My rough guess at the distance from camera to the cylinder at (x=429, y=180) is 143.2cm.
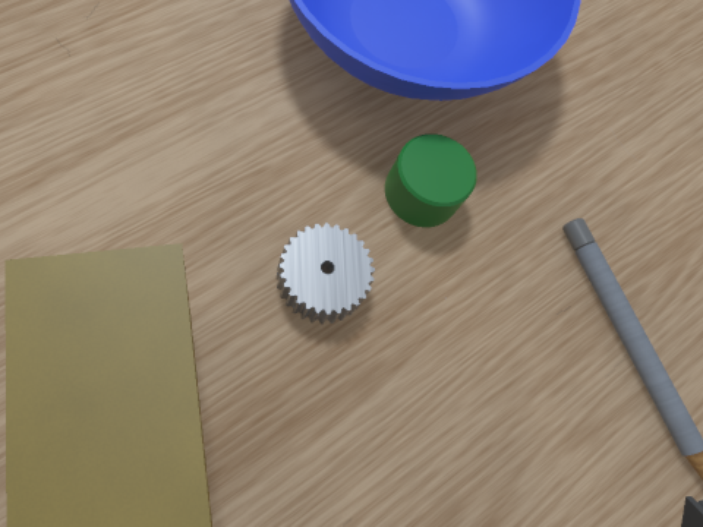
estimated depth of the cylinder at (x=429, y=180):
27.5cm
